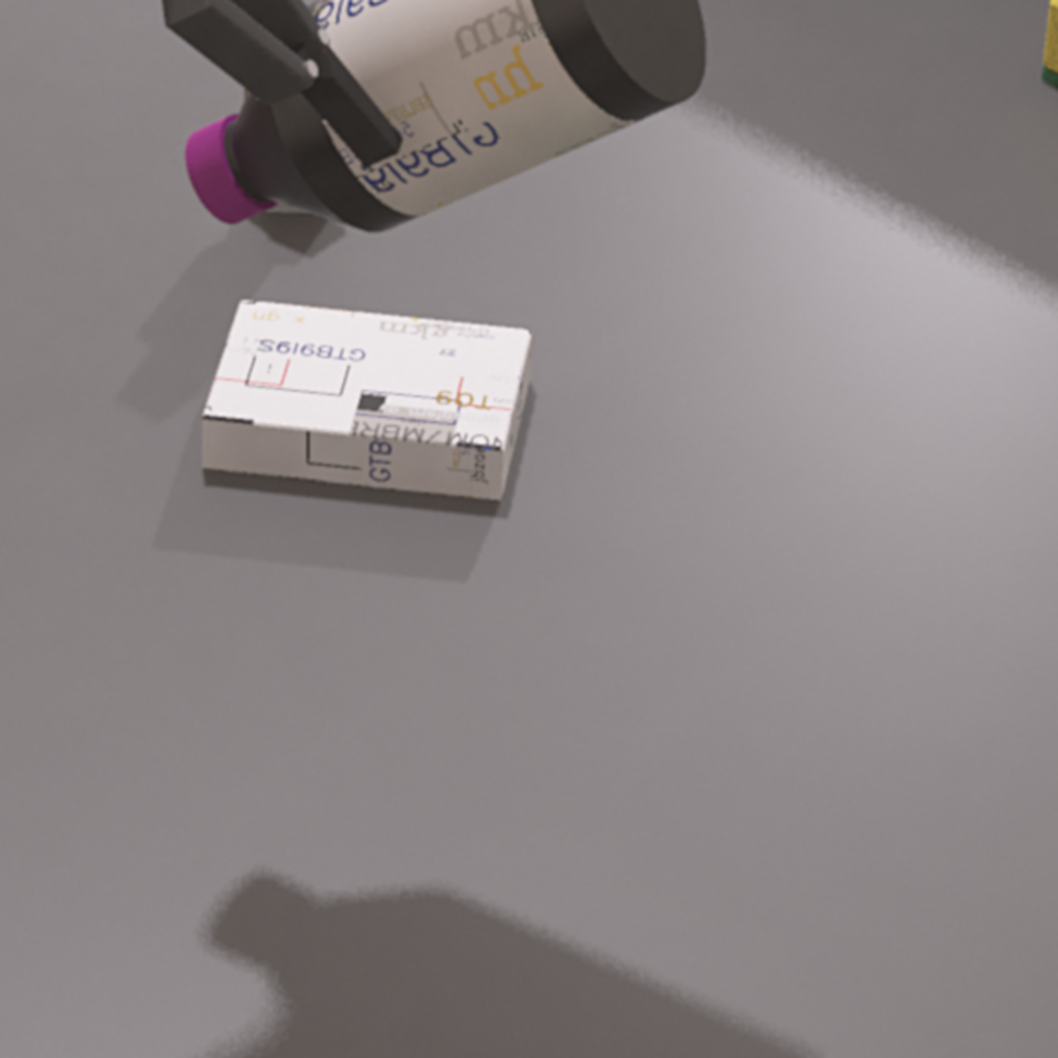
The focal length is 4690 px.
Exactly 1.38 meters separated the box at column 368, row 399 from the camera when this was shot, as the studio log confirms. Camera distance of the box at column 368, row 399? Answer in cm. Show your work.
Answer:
Distance ~ 138.0 cm (as stated)
Answer: 138.0 cm
